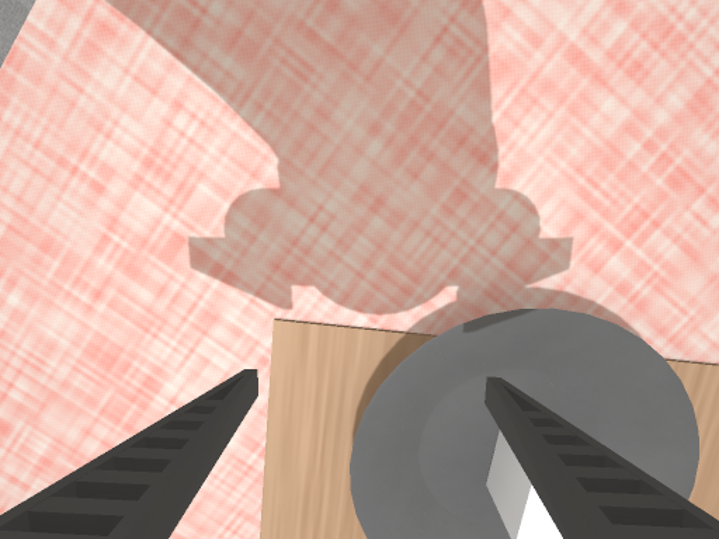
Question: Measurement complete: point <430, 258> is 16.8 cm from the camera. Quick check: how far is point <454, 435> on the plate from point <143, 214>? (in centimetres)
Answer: As the crow flies, point <454, 435> on the plate to point <143, 214> is 20.2 cm.

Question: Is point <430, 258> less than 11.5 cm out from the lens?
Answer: no

